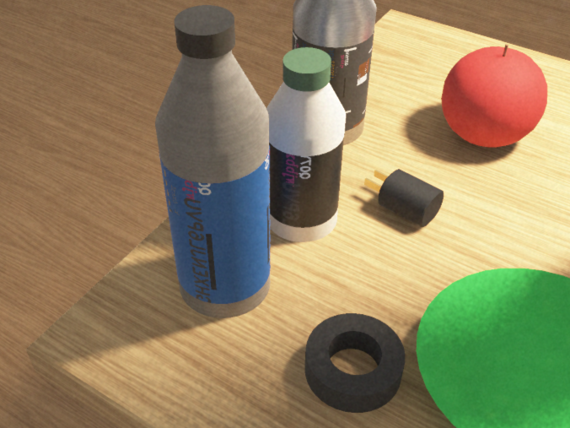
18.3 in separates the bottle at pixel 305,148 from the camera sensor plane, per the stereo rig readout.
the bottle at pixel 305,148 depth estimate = 18.3 in
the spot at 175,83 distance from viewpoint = 14.8 in
